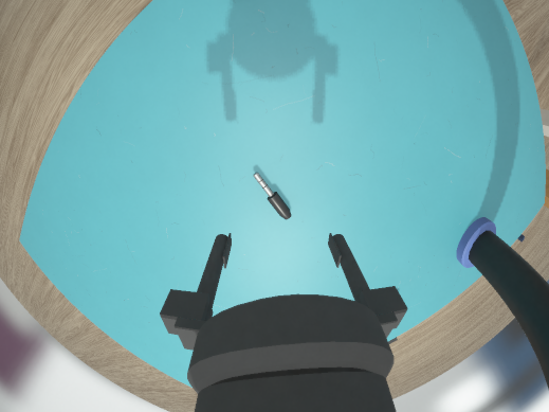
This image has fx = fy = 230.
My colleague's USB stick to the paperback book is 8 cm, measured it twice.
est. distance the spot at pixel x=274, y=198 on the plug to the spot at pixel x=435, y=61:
25 cm
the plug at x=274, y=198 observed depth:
24 cm
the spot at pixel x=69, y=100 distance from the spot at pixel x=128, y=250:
117 cm
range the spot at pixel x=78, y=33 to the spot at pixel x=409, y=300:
165 cm
